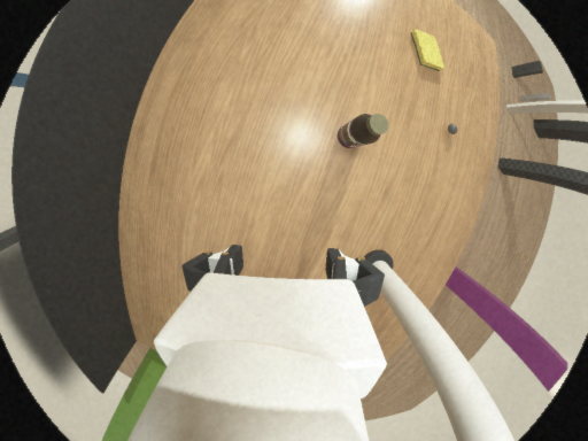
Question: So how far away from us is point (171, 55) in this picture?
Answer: 11.1in

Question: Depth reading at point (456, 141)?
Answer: 14.4in

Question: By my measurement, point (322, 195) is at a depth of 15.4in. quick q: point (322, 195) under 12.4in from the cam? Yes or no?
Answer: no

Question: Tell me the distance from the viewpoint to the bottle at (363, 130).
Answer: 9.9in

